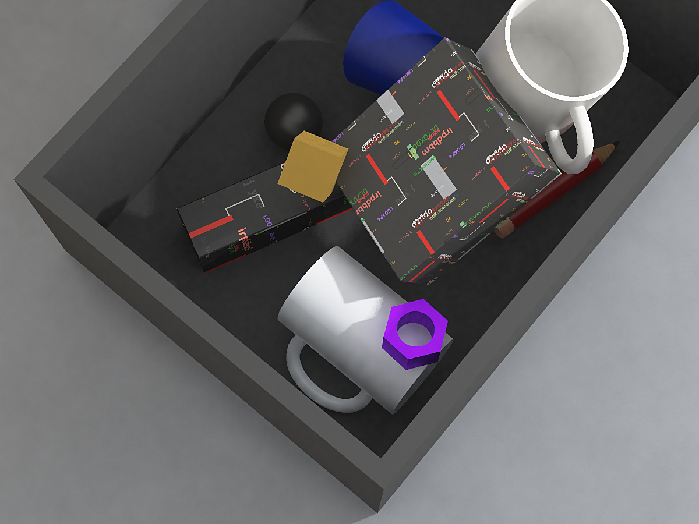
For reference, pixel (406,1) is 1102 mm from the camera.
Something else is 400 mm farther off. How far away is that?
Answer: 1502 mm.
